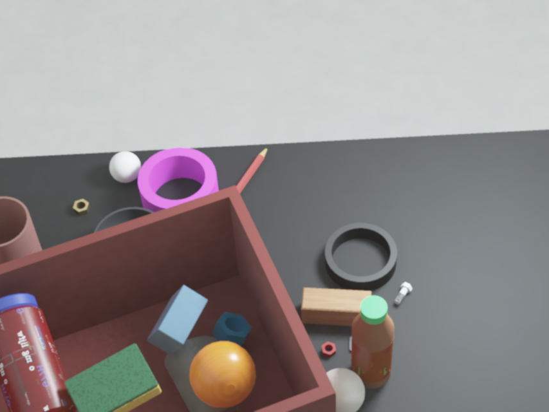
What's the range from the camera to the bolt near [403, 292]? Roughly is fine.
148 centimeters

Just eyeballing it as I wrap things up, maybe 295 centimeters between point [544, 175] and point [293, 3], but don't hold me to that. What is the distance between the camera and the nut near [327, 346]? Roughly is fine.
145 centimeters

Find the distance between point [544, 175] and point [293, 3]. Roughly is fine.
144 centimeters

